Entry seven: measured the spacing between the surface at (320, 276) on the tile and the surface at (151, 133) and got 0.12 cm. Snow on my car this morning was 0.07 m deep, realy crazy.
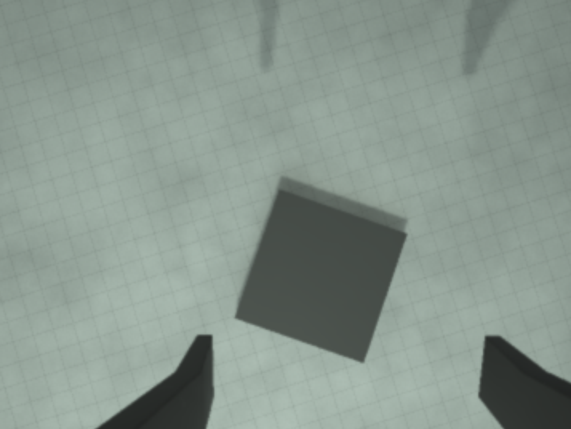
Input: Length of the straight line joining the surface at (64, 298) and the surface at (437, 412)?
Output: 0.214 m
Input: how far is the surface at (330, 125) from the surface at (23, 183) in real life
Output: 0.173 m
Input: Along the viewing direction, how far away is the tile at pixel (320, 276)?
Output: 0.231 m
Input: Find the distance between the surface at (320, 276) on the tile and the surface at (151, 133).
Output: That 0.12 cm doesn't fit this picture. I'd estimate 0.122 m.
